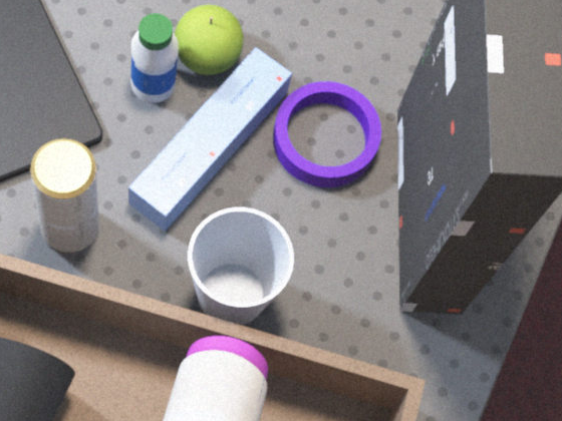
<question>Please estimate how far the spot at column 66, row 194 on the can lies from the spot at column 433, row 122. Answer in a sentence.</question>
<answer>Measured in 3D, the distance from the spot at column 66, row 194 on the can to the spot at column 433, row 122 is 304mm.</answer>
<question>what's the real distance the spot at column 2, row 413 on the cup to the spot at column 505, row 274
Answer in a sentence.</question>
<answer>In the real scene, the spot at column 2, row 413 on the cup and the spot at column 505, row 274 are separated by 471mm, point to point.</answer>
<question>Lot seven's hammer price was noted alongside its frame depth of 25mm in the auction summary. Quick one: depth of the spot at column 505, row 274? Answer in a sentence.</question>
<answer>Along the camera's viewing axis, the spot at column 505, row 274 is 1184mm out.</answer>
